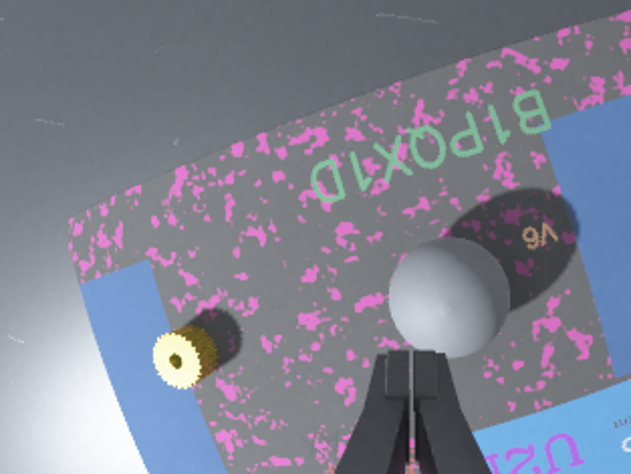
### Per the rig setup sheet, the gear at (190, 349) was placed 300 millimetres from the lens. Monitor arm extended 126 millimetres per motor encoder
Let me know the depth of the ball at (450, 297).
approximately 217 millimetres

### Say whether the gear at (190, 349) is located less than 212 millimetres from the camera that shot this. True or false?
false

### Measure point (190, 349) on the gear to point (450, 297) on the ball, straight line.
approximately 165 millimetres

